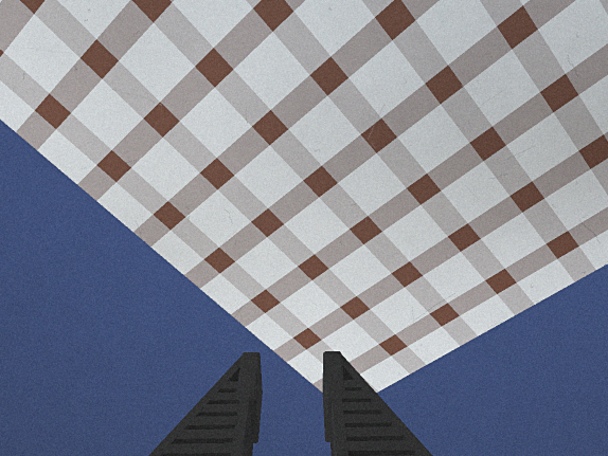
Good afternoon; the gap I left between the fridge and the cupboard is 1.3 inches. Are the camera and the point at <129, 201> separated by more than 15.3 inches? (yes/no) no
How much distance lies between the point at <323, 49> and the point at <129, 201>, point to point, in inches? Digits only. 5
